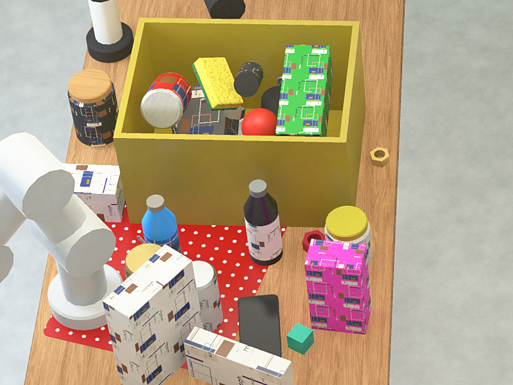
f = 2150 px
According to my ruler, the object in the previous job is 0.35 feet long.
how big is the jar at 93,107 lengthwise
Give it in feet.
approx. 0.5 feet

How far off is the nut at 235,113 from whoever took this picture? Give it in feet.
approx. 12.5 feet

